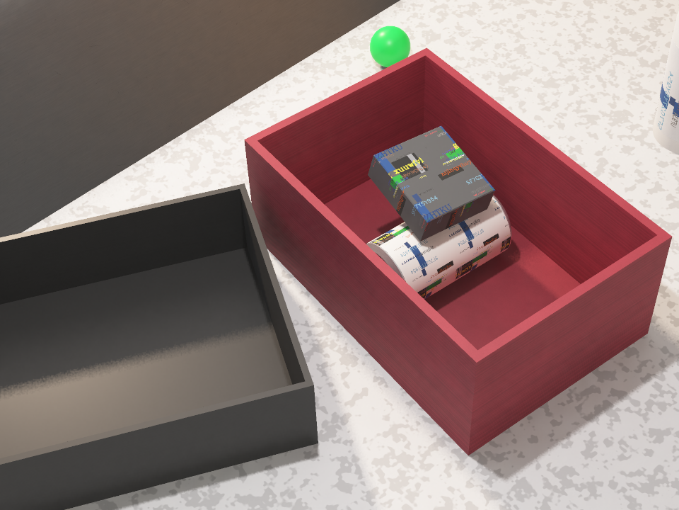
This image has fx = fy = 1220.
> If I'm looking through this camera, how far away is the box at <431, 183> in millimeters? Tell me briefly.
Looks like 1016 mm.
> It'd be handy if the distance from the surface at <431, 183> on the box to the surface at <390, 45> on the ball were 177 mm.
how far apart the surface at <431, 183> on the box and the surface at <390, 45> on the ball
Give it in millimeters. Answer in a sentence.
The distance is about 283 mm.
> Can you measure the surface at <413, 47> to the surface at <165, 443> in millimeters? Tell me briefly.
Roughly 574 mm.
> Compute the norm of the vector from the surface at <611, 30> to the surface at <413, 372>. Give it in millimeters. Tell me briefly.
536 mm or so.
